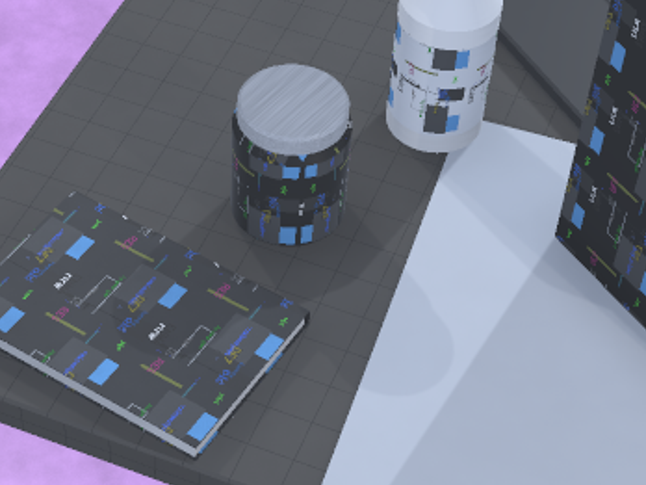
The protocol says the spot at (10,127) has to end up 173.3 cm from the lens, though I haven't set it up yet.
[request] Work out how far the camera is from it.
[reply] About 208 cm from the camera.
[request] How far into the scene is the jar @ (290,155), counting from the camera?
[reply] Roughly 98.8 cm.
